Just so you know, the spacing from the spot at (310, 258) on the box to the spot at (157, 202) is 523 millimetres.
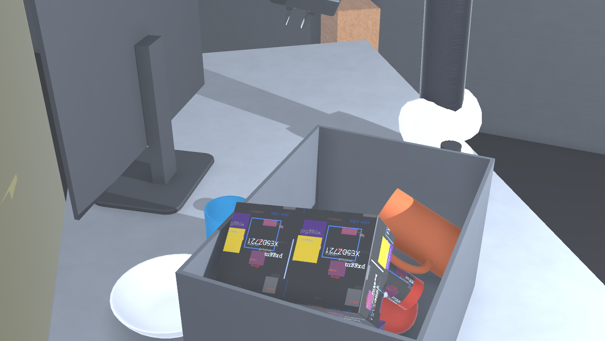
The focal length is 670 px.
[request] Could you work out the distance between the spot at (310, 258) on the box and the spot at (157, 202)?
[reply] 523 millimetres
